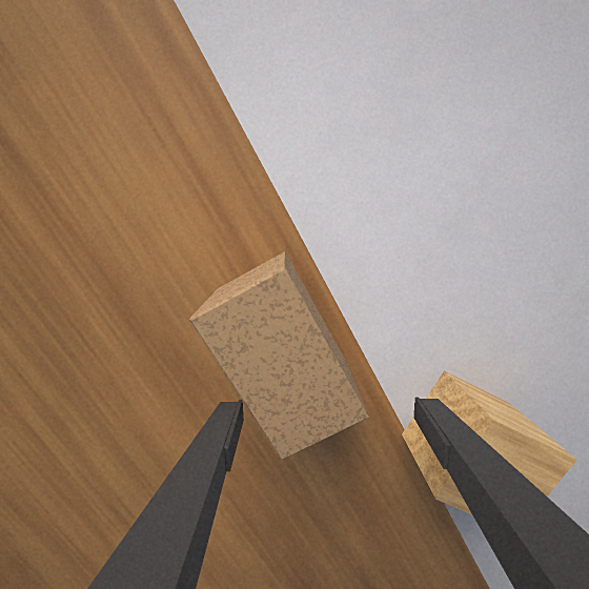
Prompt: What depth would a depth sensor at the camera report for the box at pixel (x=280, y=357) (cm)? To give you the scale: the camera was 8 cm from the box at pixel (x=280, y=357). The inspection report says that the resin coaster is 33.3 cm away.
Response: 8 cm, going by the figure you gave.

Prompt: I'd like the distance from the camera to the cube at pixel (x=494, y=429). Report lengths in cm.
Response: Depth: 9.2 cm.

